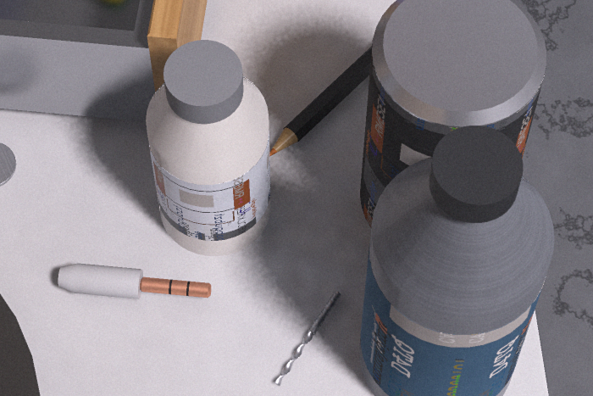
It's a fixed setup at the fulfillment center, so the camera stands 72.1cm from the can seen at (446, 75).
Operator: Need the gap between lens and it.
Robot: 72.1cm.
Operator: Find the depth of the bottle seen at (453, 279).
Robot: 66.7cm.
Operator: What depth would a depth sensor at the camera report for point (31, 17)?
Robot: 90.8cm.
